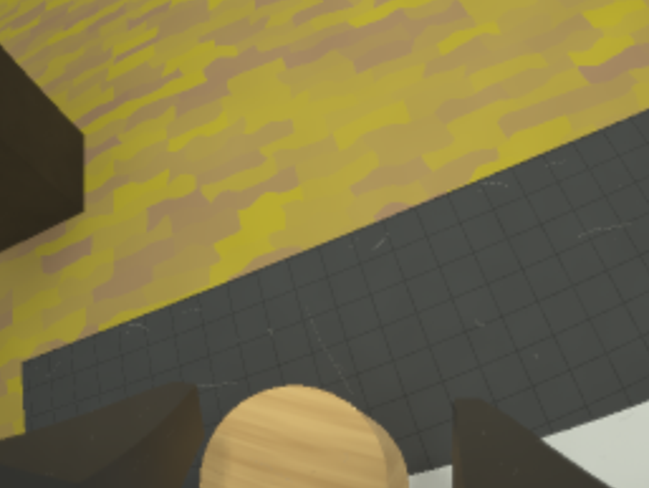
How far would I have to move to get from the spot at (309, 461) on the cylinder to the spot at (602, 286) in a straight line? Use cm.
12
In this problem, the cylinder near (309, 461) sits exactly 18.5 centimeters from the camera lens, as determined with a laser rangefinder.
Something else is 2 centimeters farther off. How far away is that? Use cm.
20.5
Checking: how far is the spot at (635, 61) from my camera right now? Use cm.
101
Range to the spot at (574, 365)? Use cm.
20.1
